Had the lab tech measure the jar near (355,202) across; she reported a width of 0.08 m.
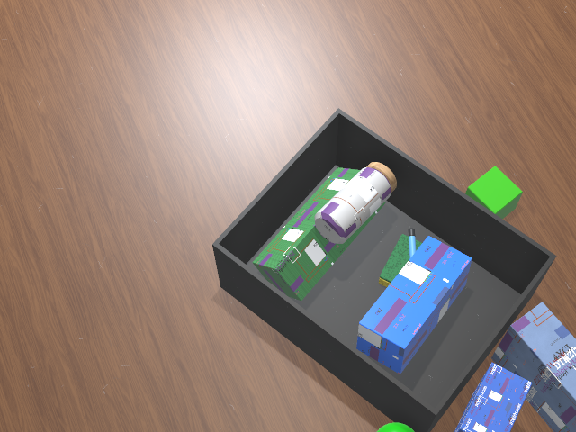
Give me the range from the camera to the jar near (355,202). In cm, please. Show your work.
Real span ≈ 8.0 cm, as given
Edge pixels: (342, 188), (369, 216)
Apparent span = √((369 - 342)² + (216 - 188)²) = 39 px
Focal length ≈ 960 px
Depth = focal length × real span / apparent span = 960 × 8.0 / 39 = 196.9 cm
